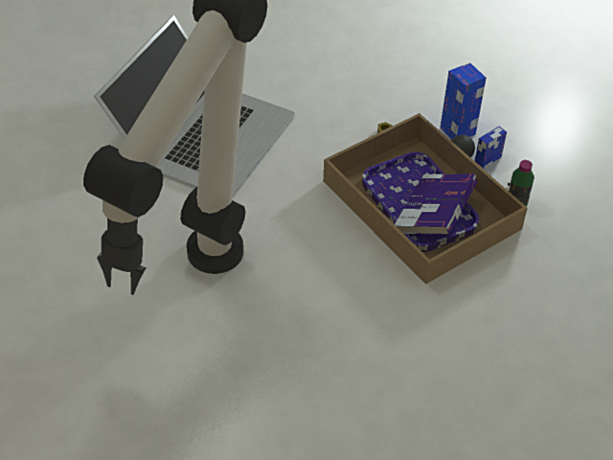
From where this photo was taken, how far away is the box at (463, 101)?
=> 2.69 metres
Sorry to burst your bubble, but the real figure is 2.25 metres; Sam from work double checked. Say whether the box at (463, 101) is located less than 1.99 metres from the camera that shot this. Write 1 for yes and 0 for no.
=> 0
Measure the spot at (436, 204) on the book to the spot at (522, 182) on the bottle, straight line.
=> 0.18 metres
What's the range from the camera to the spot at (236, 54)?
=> 1.79 metres
